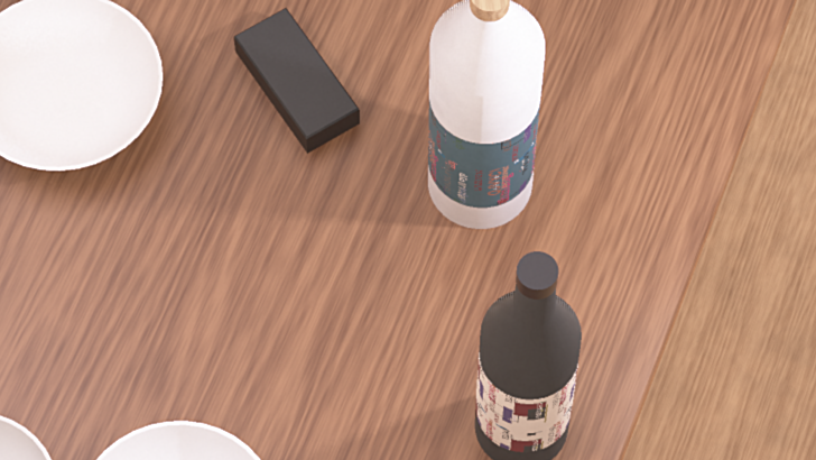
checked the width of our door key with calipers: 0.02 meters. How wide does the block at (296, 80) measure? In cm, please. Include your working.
Depth: about 230.4 cm
Edge pixels: (269, 99), (324, 60)
Size in pixels = sqrt((324 - 269)^2 + (99 - 60)^2) = 67 px
Focal length: about 2730 px
Actual size = depth * size in pixels / focal length = 230.4 * 67 / 2730 = 5.7 cm
